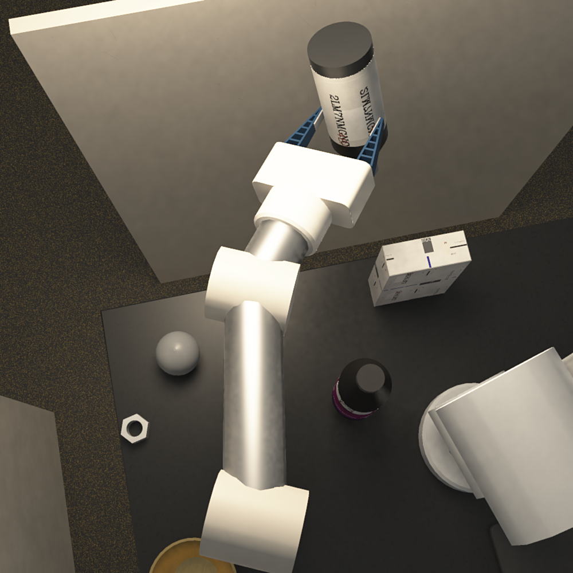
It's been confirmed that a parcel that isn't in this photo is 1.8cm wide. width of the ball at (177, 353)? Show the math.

Distance ≈ 98.8 cm
Edges: (155, 353), (199, 353)
Span in the image = 199 − 155 = 44 px
Focal length ≈ 780 px
Physical span = distance × span in the image / focal length = 98.8 × 44 / 780 = 5.6 cm
